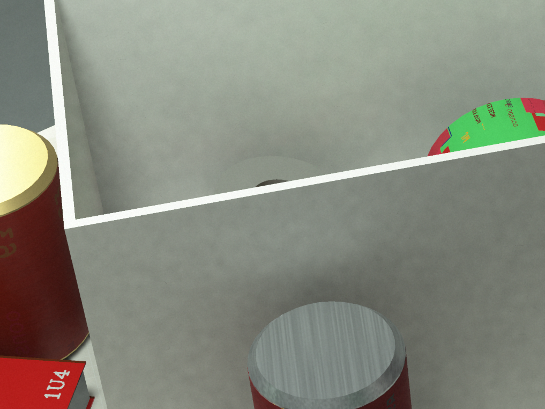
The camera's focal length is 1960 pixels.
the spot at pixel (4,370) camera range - 0.966 m
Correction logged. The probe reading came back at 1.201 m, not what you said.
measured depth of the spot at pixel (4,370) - 1.201 m
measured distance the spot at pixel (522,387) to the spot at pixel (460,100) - 0.245 m
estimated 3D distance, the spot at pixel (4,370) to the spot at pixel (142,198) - 0.174 m
